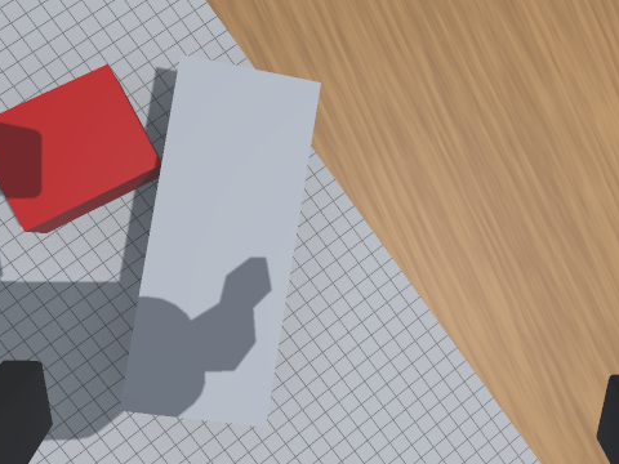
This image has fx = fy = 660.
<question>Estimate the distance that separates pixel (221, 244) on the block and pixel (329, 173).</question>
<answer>~7.8 centimeters</answer>
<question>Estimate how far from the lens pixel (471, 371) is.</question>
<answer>Pixel (471, 371) sits about 33.4 centimeters away.</answer>
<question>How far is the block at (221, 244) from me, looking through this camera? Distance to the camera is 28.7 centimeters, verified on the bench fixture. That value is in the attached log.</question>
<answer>Depth: 28.7 centimeters.</answer>
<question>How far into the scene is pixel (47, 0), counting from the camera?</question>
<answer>It's 32.7 centimeters away.</answer>
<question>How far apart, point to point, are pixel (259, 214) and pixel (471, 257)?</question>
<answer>Straight line: 12.8 centimeters.</answer>
